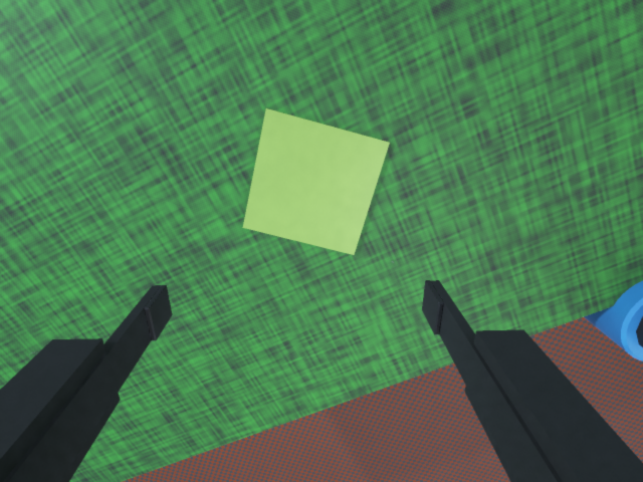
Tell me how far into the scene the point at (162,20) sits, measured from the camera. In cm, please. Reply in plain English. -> Along the camera's viewing axis, the point at (162,20) is 27.8 centimeters out.
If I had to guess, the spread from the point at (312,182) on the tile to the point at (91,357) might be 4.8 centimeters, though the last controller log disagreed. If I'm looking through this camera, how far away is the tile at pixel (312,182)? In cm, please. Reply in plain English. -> Along the camera's viewing axis, the tile at pixel (312,182) is 31.7 centimeters out.
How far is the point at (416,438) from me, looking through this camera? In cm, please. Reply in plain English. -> Measured from the camera, the point at (416,438) is 133 centimeters away.
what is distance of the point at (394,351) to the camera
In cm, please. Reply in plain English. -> The scene depth at the point at (394,351) is 38.3 centimeters.
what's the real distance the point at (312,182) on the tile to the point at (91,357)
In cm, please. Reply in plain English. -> The 3D distance between the point at (312,182) on the tile and the point at (91,357) comes to 24.5 centimeters.
